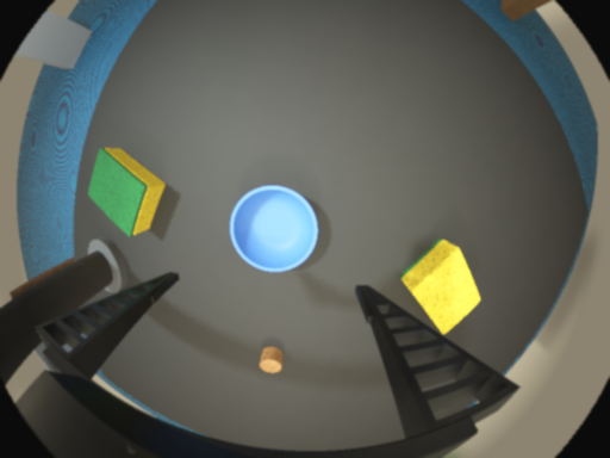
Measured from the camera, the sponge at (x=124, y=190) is 16.7 cm away.
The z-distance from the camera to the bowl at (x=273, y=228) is 21.5 cm.
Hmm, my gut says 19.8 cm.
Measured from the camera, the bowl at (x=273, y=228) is 21.5 cm away.
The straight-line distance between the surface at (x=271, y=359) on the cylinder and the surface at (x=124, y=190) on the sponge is 27.2 cm.
